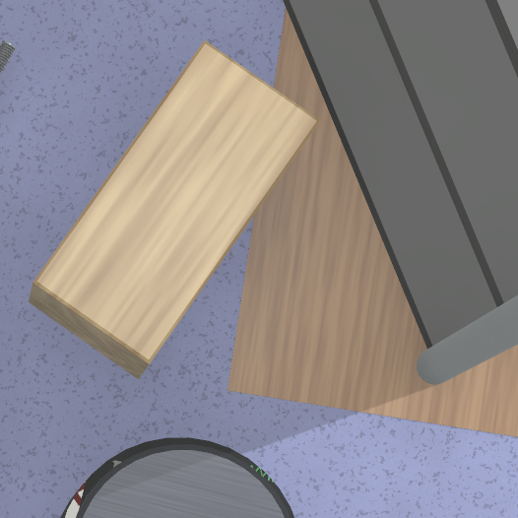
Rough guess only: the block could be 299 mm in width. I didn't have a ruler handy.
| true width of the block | 49 mm |
